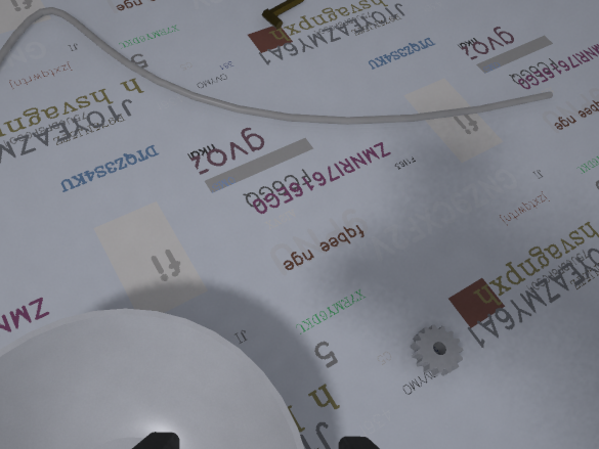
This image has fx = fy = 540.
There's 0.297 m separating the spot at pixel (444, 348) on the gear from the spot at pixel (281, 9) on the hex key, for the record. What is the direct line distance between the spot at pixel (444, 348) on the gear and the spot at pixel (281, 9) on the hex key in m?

0.297 meters

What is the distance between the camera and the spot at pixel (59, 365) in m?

~0.258 meters

